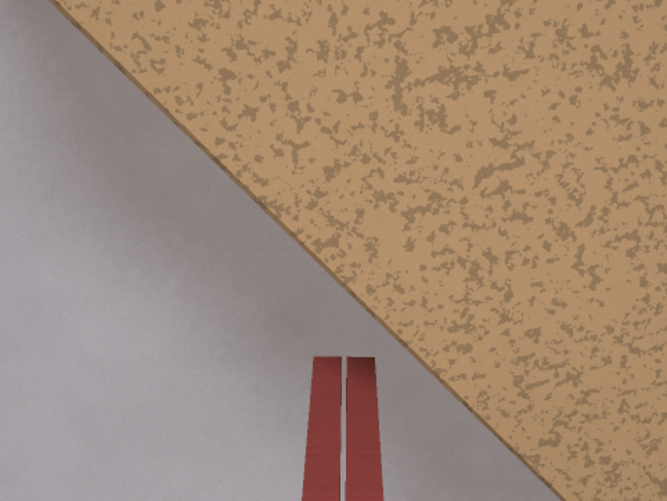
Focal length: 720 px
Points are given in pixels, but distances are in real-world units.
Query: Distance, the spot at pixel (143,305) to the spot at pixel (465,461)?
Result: 9.7 cm
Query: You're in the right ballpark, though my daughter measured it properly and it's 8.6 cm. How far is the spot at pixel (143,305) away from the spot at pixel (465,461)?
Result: 8.6 cm
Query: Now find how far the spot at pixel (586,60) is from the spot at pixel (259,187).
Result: 3.3 cm
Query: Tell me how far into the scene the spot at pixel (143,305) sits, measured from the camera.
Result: 15.7 cm
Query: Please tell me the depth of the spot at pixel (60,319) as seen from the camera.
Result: 15.8 cm
